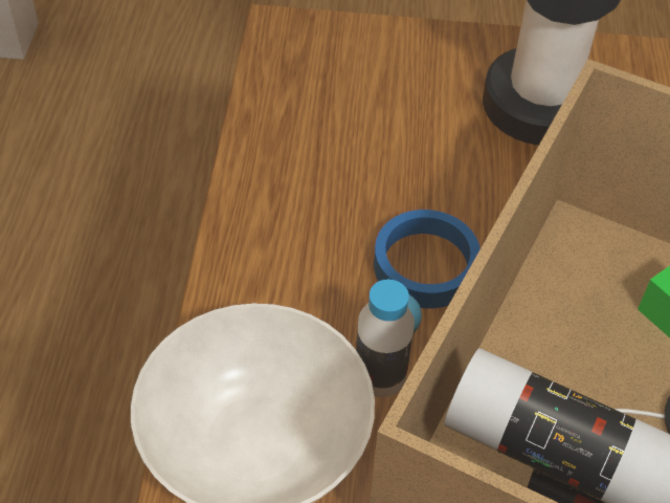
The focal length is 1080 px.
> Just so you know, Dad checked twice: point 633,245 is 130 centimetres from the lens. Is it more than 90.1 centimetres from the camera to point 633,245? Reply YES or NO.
YES
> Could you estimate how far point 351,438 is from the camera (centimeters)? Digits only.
108.9
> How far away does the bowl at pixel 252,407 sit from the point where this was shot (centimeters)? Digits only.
114.9
